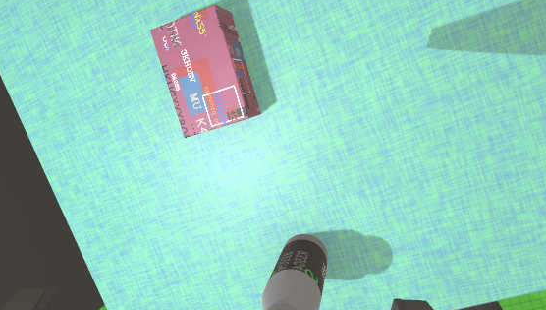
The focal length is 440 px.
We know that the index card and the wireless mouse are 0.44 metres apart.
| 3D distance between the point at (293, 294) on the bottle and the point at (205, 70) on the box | 0.19 metres |
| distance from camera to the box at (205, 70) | 0.35 metres |
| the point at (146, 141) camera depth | 0.42 metres |
